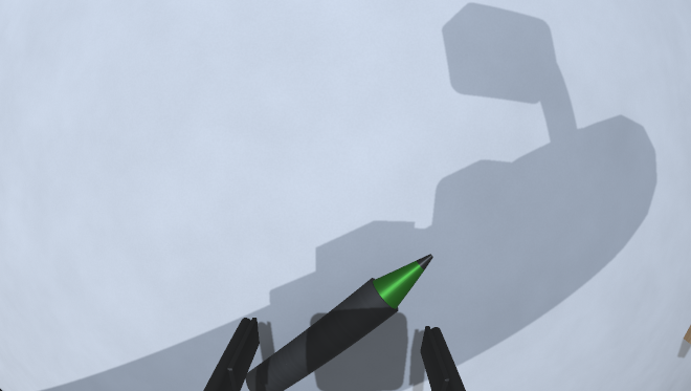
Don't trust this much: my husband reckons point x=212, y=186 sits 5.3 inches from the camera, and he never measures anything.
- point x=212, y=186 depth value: 4.6 inches
